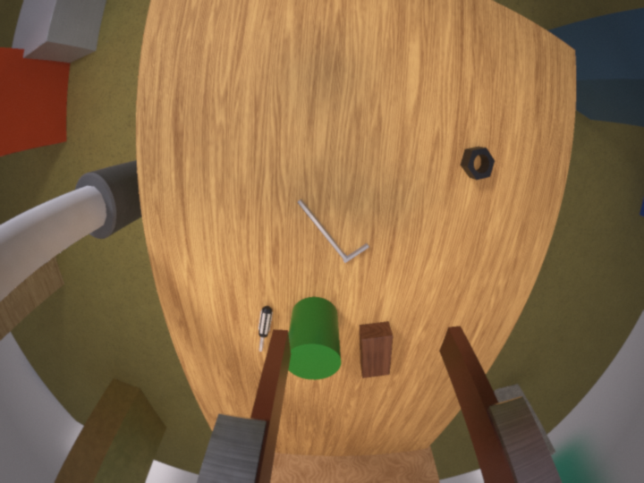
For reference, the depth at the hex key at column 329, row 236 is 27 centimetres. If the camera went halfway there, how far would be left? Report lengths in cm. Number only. 13.5
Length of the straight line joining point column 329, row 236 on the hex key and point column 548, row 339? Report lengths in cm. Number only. 221.5
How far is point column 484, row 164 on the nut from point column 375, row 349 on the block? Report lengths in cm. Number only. 25
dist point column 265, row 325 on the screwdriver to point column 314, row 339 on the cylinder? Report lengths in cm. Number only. 9.3
